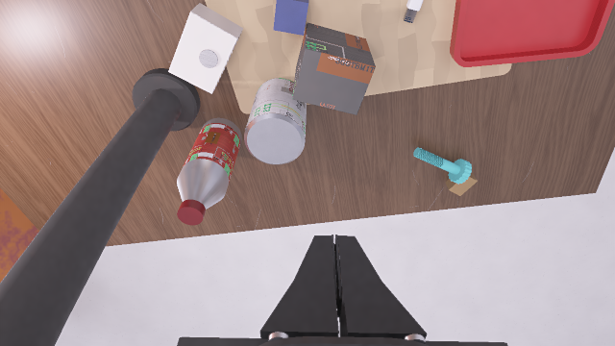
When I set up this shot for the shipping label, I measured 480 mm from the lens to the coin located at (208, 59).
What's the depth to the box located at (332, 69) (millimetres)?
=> 426
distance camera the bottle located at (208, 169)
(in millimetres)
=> 485
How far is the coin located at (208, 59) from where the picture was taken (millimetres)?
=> 480
